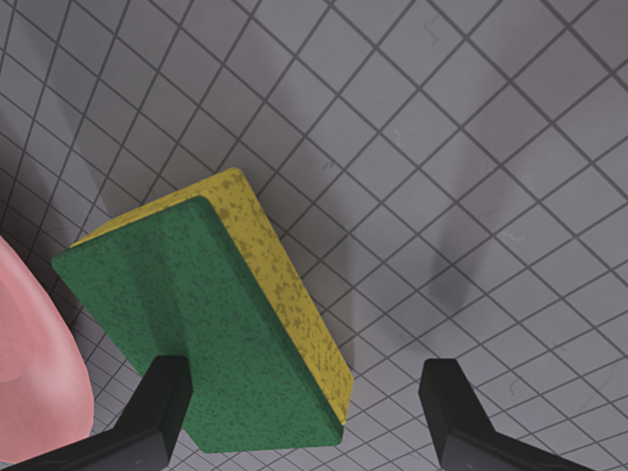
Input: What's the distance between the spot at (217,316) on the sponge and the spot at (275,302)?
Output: 0.016m
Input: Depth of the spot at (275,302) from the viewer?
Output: 0.108m
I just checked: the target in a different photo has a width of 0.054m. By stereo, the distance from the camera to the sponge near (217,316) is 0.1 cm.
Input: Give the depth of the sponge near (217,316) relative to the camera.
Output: It looks closer to 0.105m, so I'd double-check that 0.1 cm.
